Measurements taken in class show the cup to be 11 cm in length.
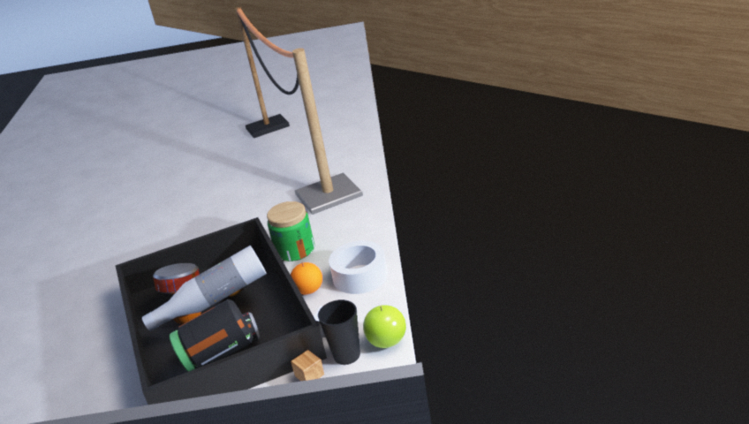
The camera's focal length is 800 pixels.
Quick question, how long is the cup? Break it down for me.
Real size ≈ 11.0 cm (from the question)
Answer: 11.0 cm
